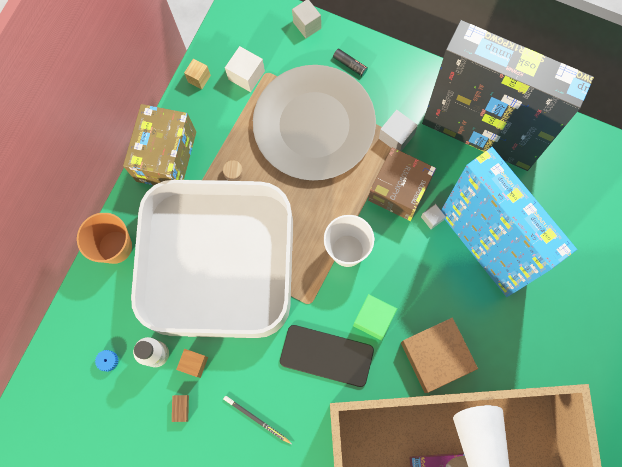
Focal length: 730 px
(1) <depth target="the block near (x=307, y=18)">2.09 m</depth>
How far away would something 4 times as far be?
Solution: 8.36 m
